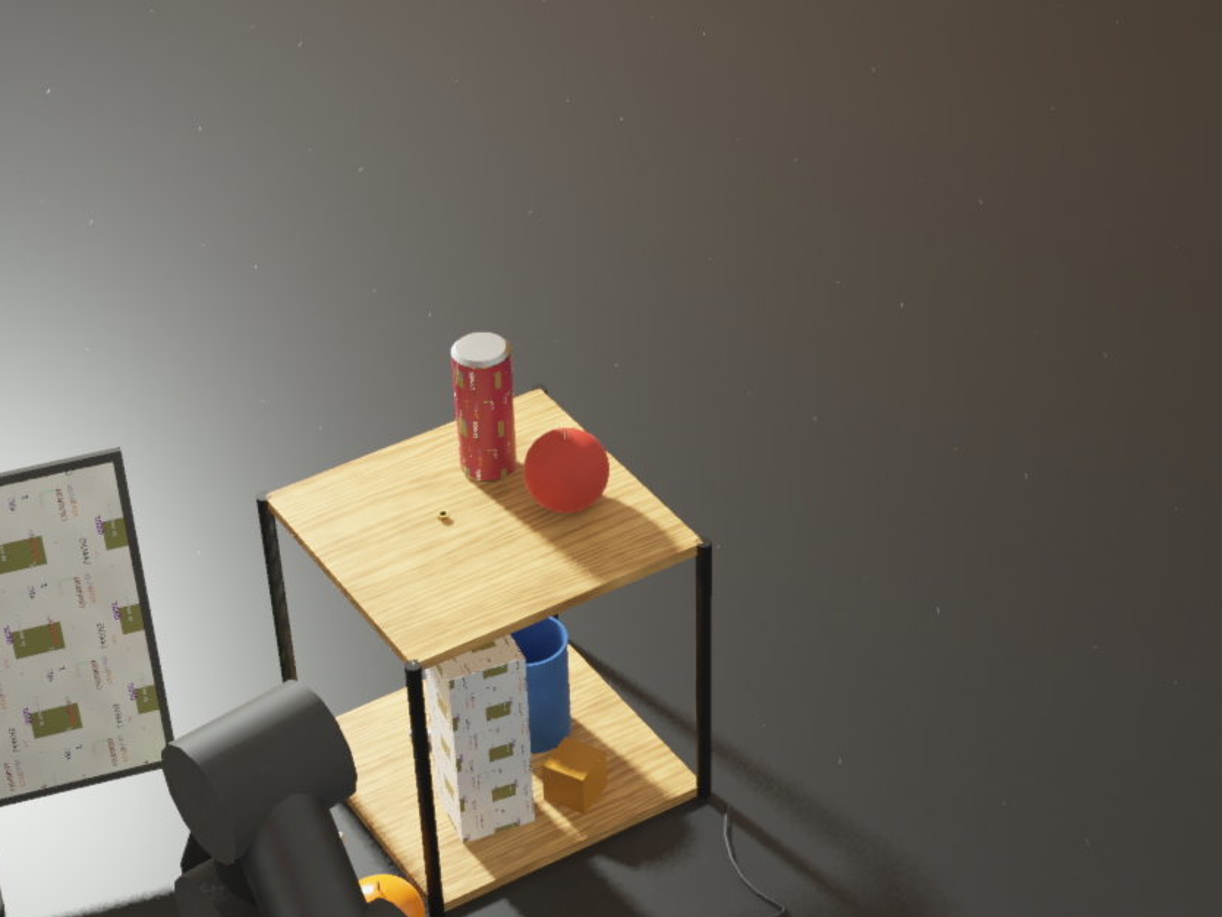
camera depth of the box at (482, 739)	2.4 m
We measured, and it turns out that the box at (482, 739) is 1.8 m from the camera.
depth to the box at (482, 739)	1.8 m
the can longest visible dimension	0.1 m
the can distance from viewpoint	1.8 m
